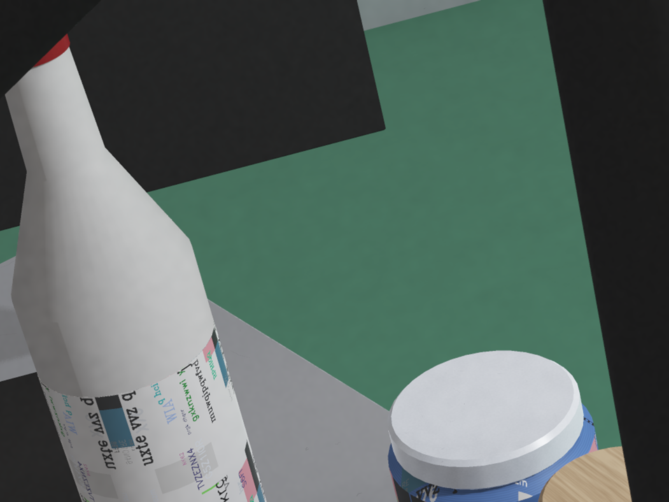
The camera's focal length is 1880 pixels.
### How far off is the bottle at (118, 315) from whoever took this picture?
73.3 centimetres

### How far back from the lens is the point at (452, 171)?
283.1 centimetres

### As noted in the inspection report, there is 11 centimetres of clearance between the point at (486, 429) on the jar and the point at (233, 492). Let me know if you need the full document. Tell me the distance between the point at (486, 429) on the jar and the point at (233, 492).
11 centimetres

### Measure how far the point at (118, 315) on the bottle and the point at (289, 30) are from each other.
20.7 centimetres

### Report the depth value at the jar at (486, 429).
73.7 centimetres

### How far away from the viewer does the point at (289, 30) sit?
86.6 centimetres

